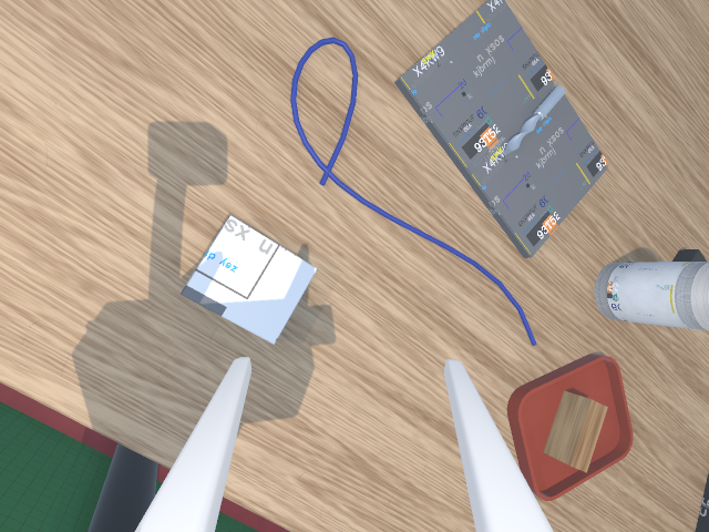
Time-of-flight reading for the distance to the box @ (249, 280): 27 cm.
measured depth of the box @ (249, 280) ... 27 cm.
